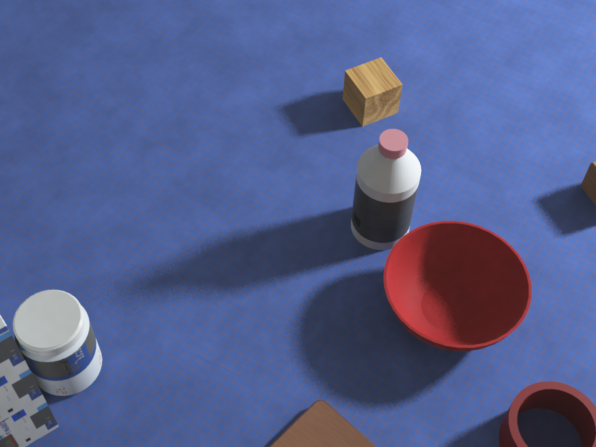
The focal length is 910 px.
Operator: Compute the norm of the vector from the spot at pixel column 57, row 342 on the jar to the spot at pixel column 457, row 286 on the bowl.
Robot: 43.9 centimeters
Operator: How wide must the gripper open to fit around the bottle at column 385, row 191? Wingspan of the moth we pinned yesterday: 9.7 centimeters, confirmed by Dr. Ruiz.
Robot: 6.7 centimeters
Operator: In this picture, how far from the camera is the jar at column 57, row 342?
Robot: 86.6 centimeters
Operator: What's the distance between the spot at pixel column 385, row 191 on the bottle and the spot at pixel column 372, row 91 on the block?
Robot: 20.5 centimeters
